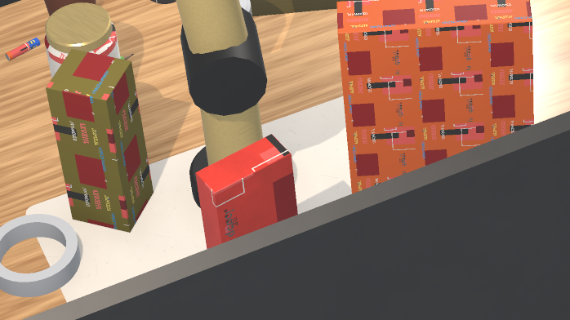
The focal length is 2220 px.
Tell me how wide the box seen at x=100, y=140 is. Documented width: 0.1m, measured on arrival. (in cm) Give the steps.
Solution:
Physical size = 10.0 cm (as stated)
Answer: 10.0 cm
